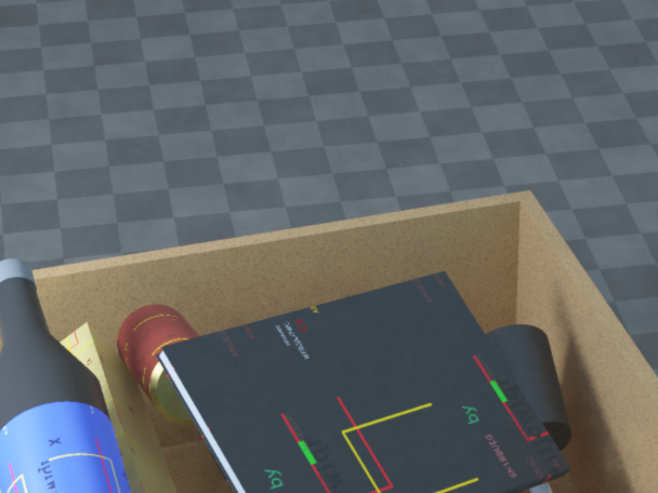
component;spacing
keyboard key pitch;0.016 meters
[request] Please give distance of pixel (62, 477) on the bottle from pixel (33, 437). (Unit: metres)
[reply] 0.04 meters
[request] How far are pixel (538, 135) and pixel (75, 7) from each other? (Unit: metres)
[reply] 0.53 meters
